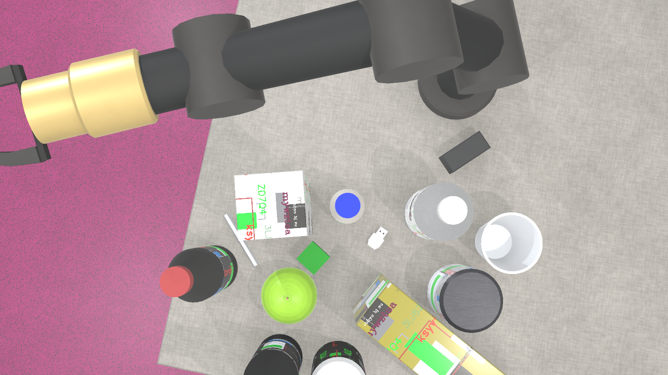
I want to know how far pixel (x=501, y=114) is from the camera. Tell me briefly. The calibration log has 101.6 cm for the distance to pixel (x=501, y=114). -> No need to estimate: it's 101.6 cm.
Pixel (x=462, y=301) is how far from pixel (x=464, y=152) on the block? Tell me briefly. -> Straight line: 21.9 cm.
